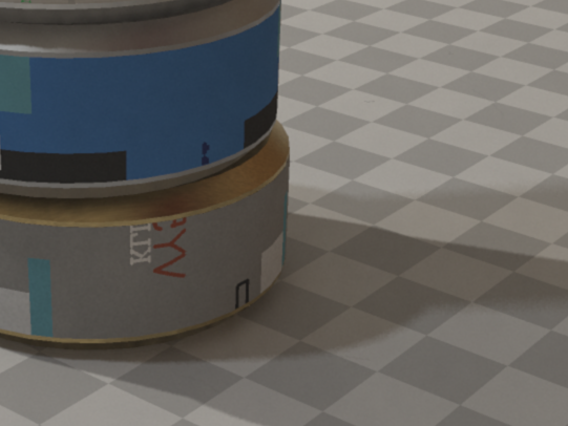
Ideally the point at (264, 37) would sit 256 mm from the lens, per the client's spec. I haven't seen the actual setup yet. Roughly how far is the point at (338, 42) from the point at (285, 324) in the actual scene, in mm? 192 mm
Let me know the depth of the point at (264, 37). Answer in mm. 286 mm
